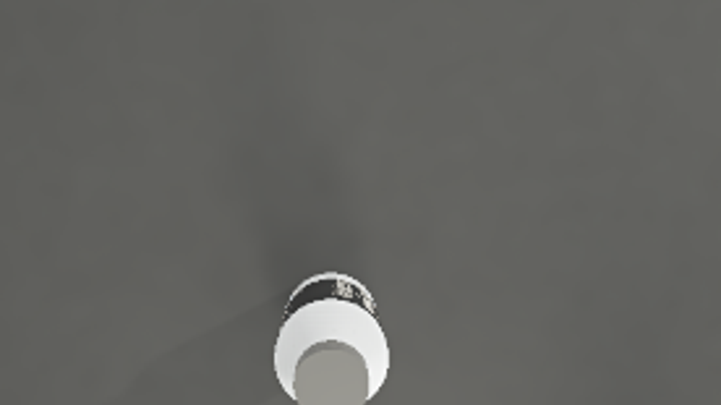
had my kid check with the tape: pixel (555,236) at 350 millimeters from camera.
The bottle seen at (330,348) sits 243 millimeters from the camera.
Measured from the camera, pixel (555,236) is 350 millimeters away.
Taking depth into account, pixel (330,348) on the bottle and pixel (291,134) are 135 millimeters apart.
